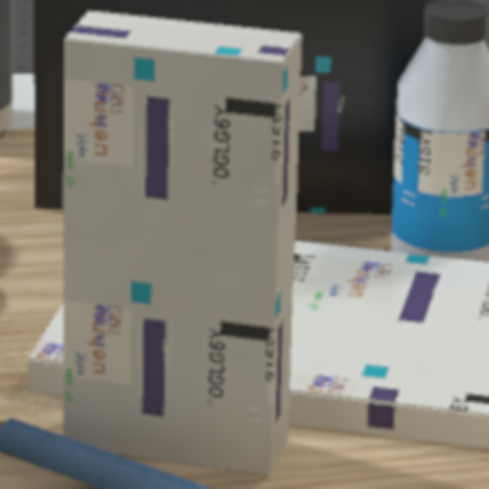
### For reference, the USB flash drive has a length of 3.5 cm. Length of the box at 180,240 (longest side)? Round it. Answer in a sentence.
It's about 19 cm long.

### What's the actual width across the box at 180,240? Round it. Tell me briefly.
roughly 10 cm

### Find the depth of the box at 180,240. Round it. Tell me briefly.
About 123 cm from the camera.

